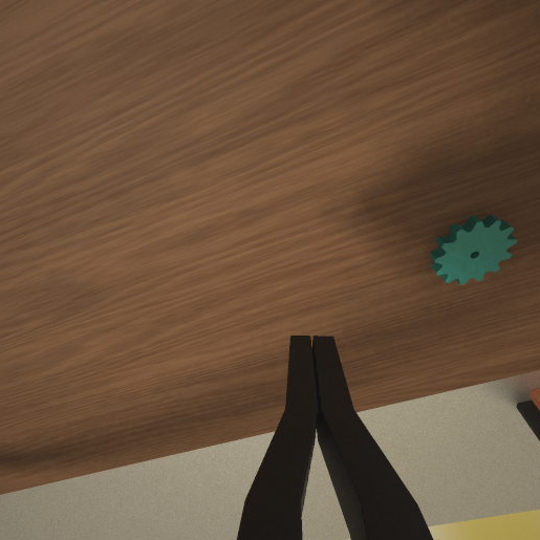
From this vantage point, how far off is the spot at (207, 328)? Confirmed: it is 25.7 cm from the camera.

25.7 cm

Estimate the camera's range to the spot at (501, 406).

~200.1 cm

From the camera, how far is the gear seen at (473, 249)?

~21.3 cm

